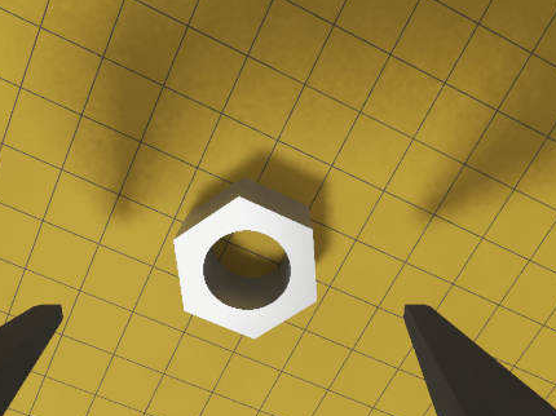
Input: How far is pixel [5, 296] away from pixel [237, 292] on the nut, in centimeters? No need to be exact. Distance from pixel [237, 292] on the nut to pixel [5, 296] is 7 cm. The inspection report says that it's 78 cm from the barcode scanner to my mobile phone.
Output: It's 7 cm, as stated.
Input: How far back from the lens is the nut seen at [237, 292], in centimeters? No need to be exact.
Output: 14 cm.
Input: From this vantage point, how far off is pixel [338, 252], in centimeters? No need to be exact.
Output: Depth: 14 cm.
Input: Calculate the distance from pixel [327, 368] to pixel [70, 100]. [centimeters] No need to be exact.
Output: It comes to 11 cm.
